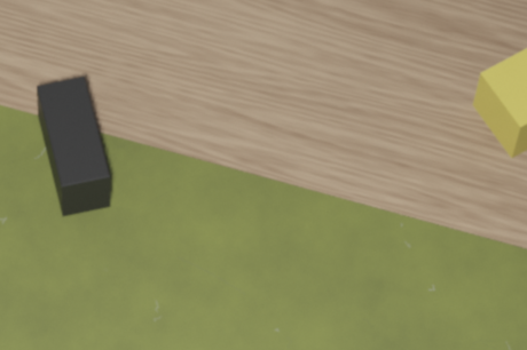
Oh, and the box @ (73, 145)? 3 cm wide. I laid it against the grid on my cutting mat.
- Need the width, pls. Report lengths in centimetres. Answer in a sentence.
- The stated value is 3 cm.
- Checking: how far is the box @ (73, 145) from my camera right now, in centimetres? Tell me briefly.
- 155 cm.
